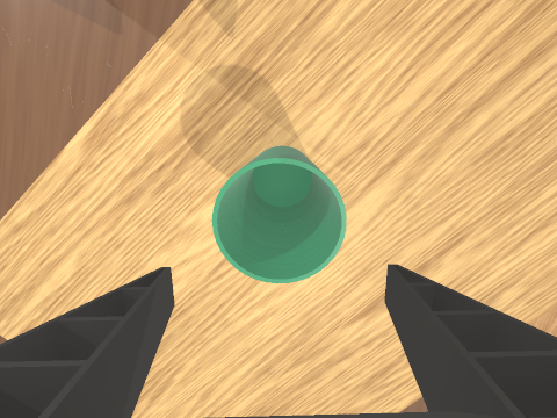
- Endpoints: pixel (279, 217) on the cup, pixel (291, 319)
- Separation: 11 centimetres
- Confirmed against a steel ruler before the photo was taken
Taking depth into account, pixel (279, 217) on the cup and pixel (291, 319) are 11 centimetres apart.
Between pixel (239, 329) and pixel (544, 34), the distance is 33.5 centimetres.
